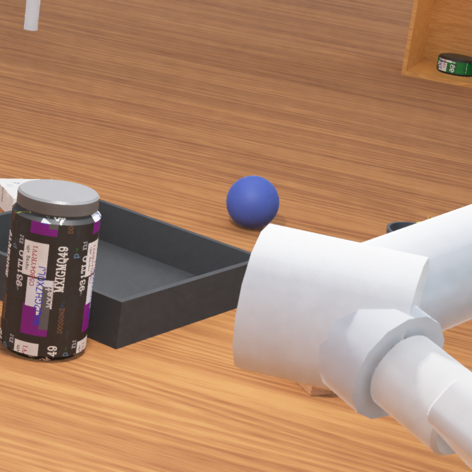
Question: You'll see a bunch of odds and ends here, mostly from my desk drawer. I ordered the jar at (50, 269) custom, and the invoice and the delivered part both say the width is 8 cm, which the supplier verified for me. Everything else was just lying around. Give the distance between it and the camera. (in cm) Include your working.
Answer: Actual size ≈ 8.0 cm (your figure)
Edge pixels: (6, 265), (94, 274)
Size in pixels = √((94 − 6)² + (274 − 265)²) = 88 px
Focal length ≈ 1450 px
Depth = focal length × actual size ÷ size in pixels = 1450 × 8.0 ÷ 88 = 131.8 cm
